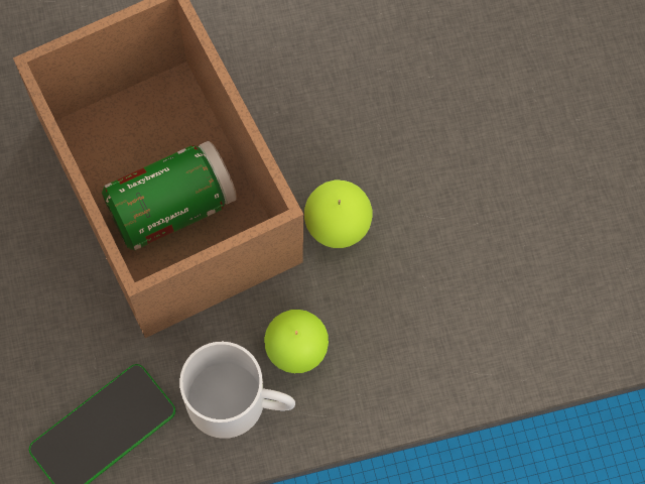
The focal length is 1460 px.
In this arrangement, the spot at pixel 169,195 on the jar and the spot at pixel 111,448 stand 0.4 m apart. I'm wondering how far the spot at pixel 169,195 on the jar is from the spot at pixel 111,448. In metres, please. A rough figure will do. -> 0.4 m
